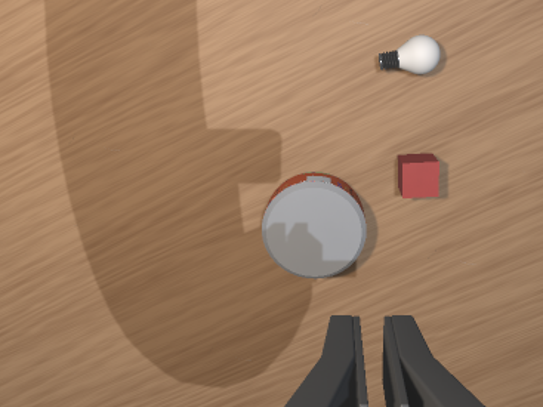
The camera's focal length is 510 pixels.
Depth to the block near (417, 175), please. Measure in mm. 387
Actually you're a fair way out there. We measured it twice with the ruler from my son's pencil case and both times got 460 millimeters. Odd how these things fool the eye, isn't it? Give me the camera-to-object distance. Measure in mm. 460
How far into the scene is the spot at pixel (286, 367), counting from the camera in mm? 586
